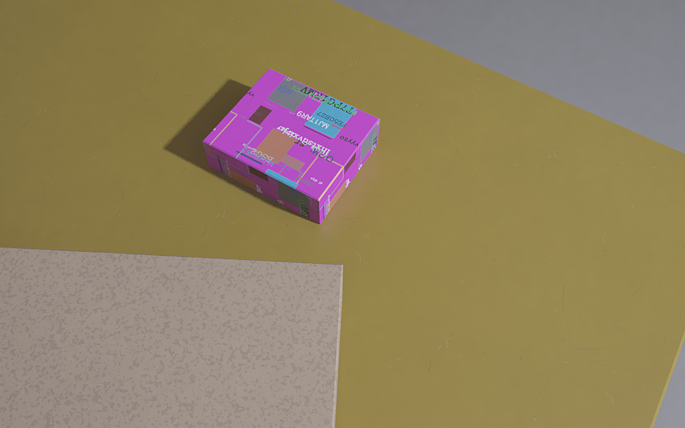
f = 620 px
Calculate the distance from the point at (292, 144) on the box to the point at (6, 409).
roughly 0.208 m

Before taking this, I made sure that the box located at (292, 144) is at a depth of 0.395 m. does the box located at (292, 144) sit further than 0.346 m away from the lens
yes

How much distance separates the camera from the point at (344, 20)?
roughly 0.499 m

